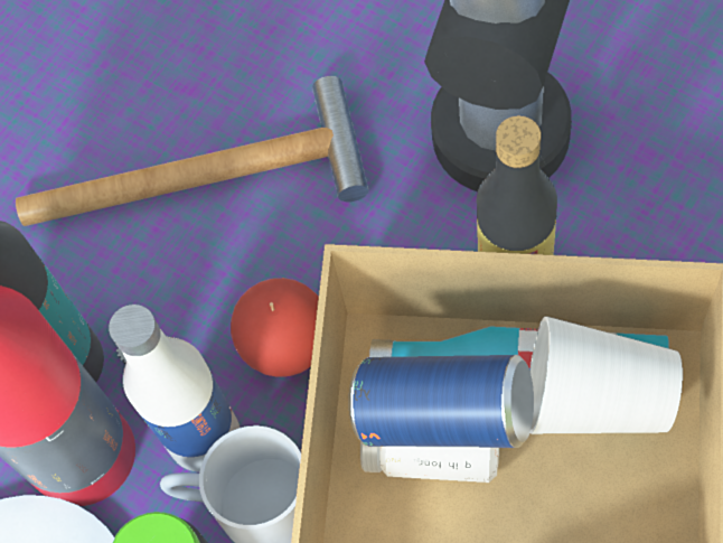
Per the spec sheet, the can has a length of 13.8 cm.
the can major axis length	13.8 cm
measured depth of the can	100.3 cm
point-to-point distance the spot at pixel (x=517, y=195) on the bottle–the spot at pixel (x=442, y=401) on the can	16.3 cm
